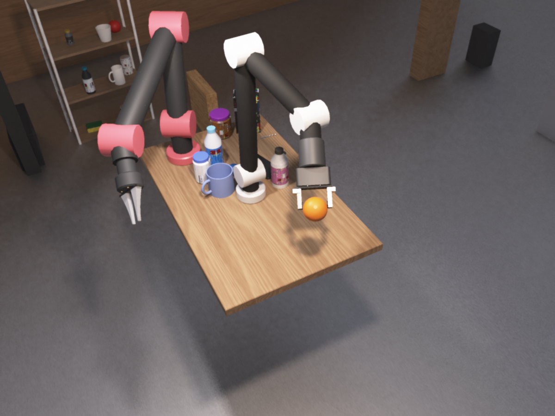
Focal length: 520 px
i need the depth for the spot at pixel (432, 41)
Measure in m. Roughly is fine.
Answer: 3.8
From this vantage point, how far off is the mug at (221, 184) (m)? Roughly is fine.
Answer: 1.7
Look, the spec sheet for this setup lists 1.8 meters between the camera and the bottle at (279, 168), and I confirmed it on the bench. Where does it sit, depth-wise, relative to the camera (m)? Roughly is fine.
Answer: 1.8
